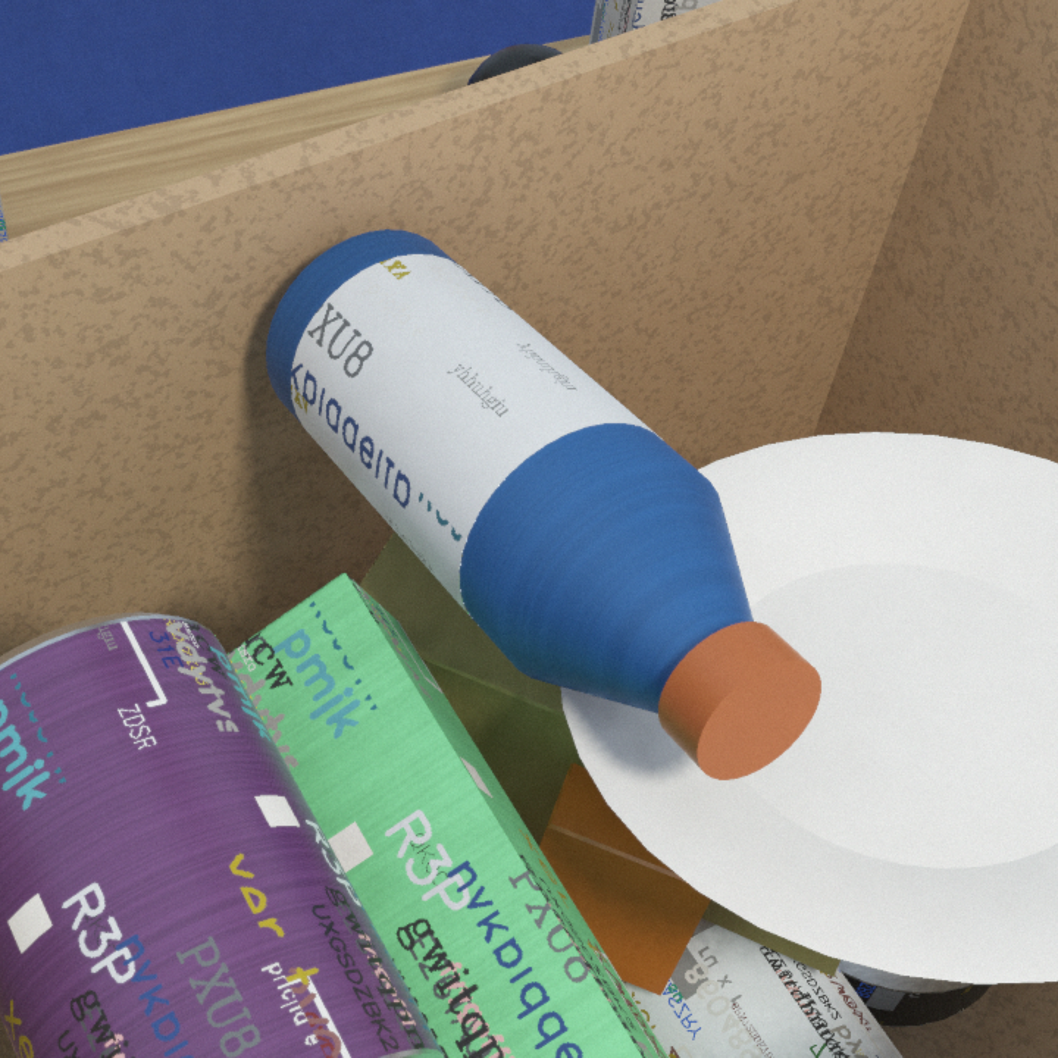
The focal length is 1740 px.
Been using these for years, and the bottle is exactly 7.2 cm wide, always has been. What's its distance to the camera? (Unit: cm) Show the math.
True size ≈ 7.2 cm (as stated)
Edge pixels: (456, 599), (637, 418)
Size in the image = √((637 − 456)² + (599 − 418)²) = 256 px
Distance = focal length × true size ÷ size in the image = 1740 × 7.2 ÷ 256 = 48.9 cm
